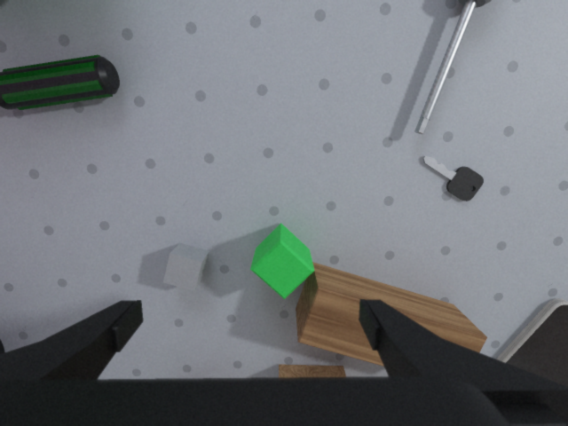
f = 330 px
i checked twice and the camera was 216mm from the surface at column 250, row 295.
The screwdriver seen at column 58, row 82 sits 168mm from the camera.
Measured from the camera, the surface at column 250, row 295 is 216mm away.
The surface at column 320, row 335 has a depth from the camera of 179mm.
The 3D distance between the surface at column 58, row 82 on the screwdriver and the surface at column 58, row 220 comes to 84mm.
